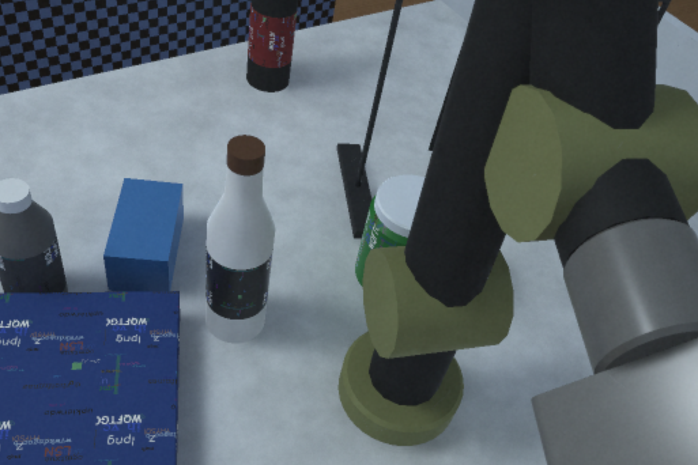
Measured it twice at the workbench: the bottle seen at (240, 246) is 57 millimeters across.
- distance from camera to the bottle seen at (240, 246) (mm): 614
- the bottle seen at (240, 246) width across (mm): 57
